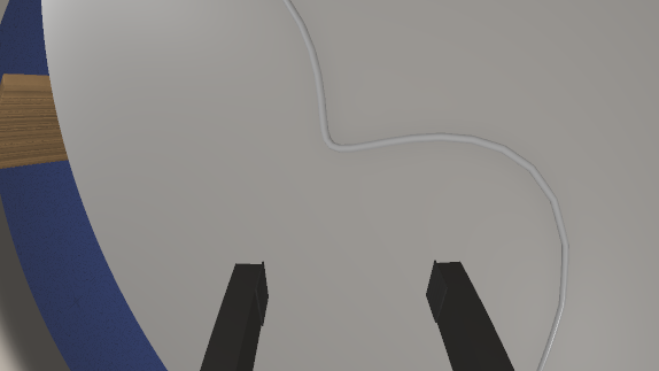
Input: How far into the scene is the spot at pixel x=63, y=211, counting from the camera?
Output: 188 centimetres
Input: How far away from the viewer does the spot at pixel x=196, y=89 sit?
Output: 22 centimetres
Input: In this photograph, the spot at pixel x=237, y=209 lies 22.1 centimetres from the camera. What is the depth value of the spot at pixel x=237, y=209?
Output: 22.1 centimetres
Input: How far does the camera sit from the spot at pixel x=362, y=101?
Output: 18.1 centimetres
